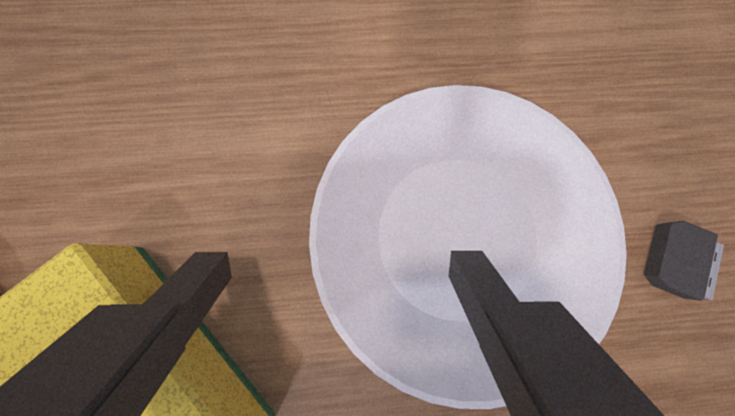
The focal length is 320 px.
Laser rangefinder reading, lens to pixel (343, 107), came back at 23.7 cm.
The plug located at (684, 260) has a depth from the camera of 21.9 cm.
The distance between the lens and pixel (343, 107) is 23.7 cm.
